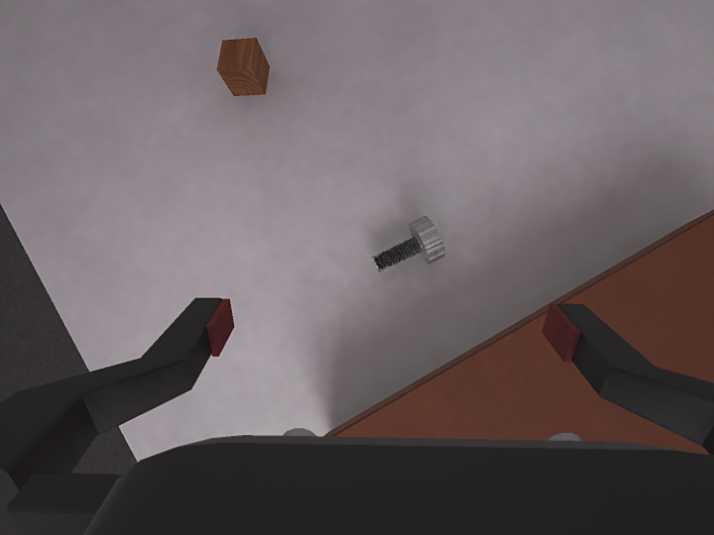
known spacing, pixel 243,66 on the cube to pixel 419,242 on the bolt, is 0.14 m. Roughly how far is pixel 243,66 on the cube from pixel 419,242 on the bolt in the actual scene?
0.14 m
